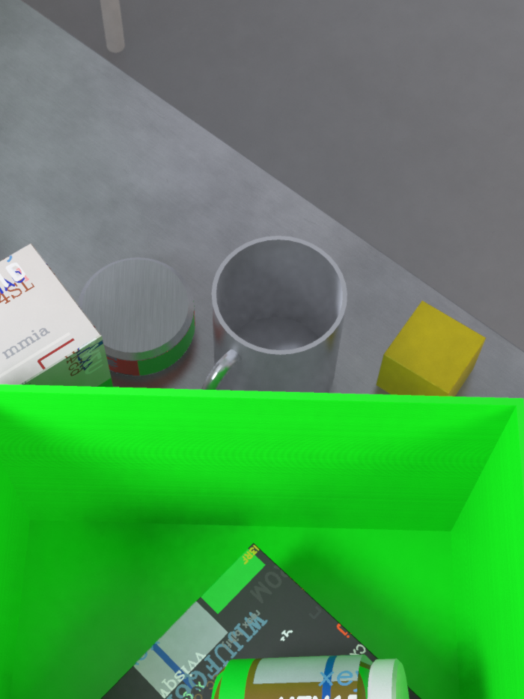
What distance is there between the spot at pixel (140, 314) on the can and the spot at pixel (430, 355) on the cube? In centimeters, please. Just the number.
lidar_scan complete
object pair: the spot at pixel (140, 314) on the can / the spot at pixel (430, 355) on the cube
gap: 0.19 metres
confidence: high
19
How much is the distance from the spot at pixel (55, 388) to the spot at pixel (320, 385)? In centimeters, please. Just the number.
22.9
